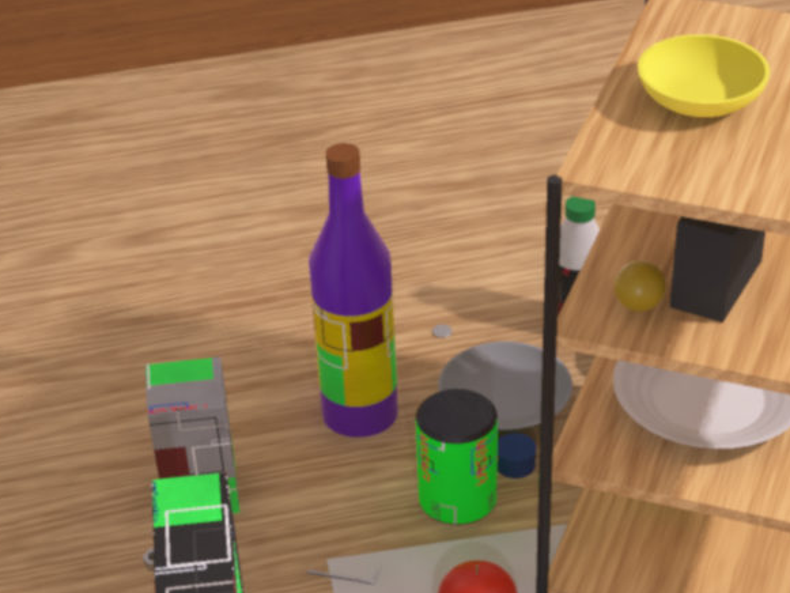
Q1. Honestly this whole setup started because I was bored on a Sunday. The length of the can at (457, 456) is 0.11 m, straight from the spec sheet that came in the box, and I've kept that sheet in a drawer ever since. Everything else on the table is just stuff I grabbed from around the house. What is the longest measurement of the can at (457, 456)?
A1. 0.11 m.

